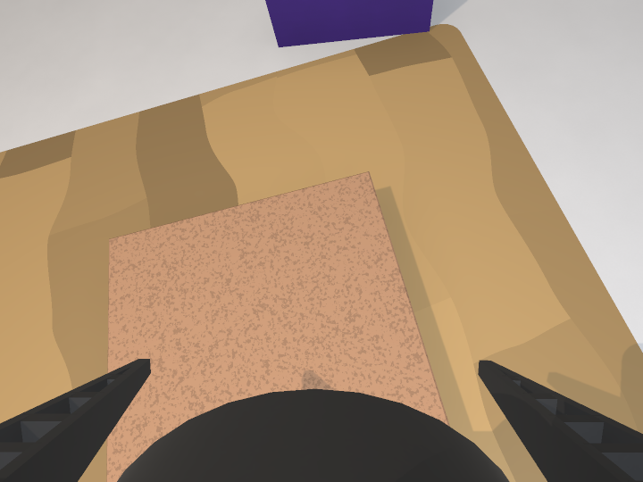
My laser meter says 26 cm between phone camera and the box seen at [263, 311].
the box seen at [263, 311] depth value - 26 cm
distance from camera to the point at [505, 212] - 30.5 cm
